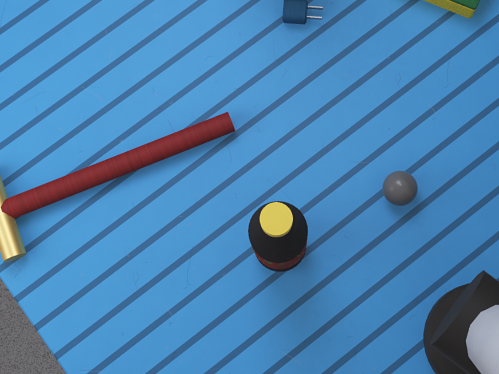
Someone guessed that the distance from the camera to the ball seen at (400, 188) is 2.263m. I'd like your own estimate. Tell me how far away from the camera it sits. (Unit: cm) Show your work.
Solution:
Actual span ~ 3.8 cm
Endpoints: (387, 200), (412, 176)
Span in the image = sqrt((412 - 387)**2 + (200 - 176)**2) = 35 px
Focal length ~ 970 px
Distance from the camera = focal length * actual span / span in the image = 970 * 3.8 / 35 = 105.3 cm
